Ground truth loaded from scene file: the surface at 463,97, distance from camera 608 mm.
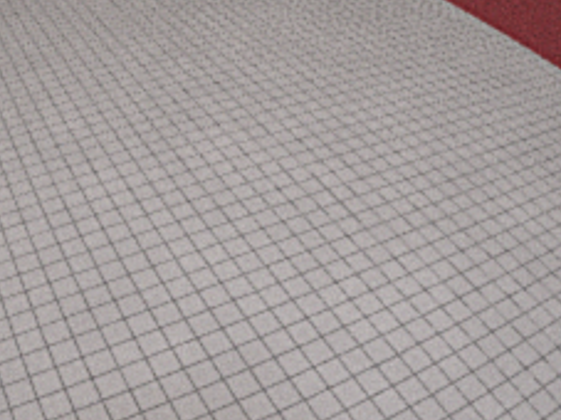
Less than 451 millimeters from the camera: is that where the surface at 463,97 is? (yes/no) no
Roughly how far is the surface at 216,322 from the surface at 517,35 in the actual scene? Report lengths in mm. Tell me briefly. 2468 millimeters
